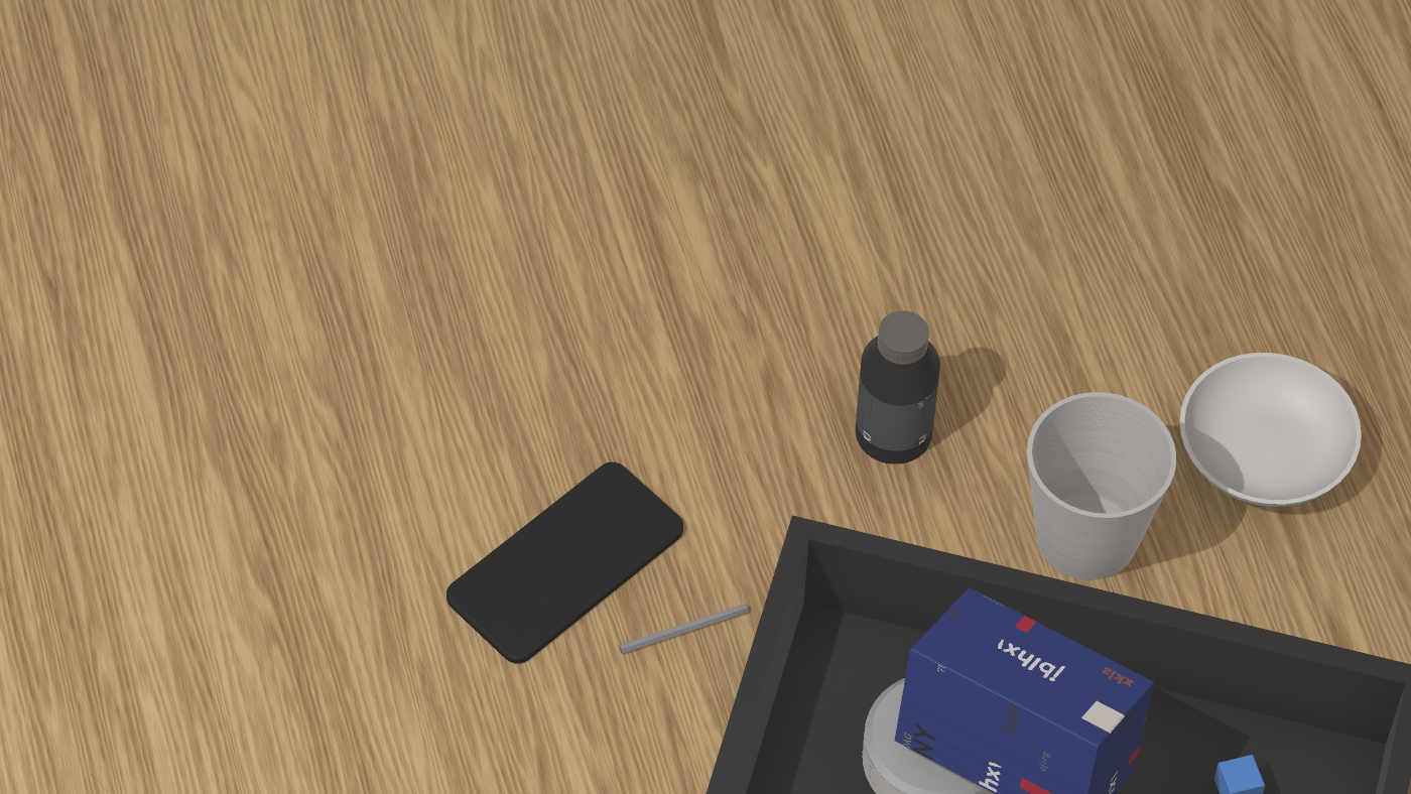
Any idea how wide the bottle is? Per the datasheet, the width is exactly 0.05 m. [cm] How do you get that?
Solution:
Physical size ≈ 5.0 cm (from the question)
There's nothing to calculate: the width is 5.0 cm.
